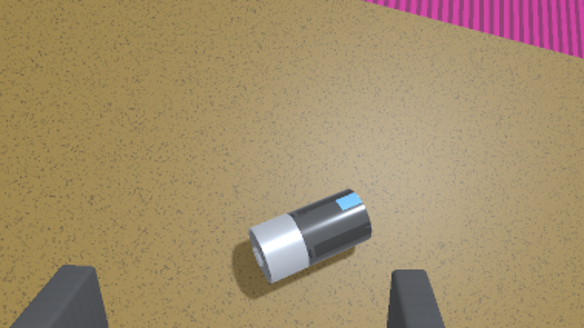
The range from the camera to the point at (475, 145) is 10 inches.
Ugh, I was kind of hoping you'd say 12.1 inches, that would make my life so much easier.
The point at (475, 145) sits 10 inches from the camera.
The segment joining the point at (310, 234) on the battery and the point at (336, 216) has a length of 0.6 inches.
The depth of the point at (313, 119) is 9.7 inches.
